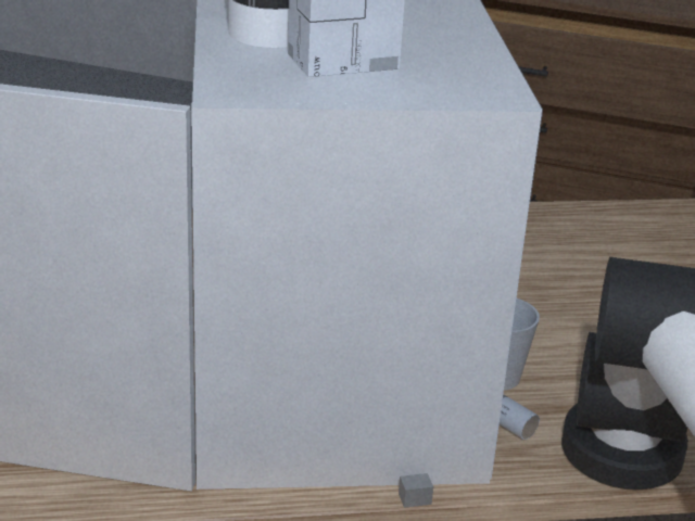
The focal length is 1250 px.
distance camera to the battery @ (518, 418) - 143.3 centimeters
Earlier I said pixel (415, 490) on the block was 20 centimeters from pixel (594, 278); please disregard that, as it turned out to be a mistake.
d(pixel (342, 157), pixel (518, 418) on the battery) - 43.6 centimeters
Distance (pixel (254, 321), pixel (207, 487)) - 21.7 centimeters
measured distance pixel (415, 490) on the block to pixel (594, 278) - 57.6 centimeters
